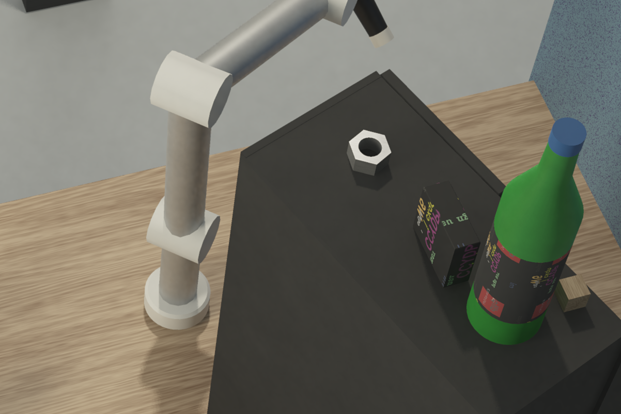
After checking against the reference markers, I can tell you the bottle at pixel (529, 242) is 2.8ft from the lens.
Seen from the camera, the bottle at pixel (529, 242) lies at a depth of 2.8ft.
